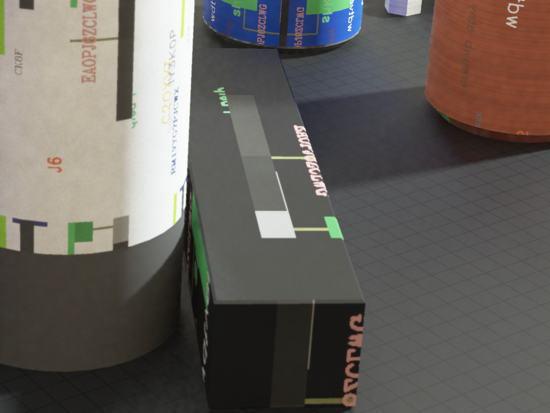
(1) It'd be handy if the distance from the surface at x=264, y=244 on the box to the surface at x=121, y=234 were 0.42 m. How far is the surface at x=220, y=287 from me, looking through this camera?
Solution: I'd estimate 0.486 m.
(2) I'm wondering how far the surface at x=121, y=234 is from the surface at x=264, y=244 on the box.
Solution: Looks like 0.045 m.
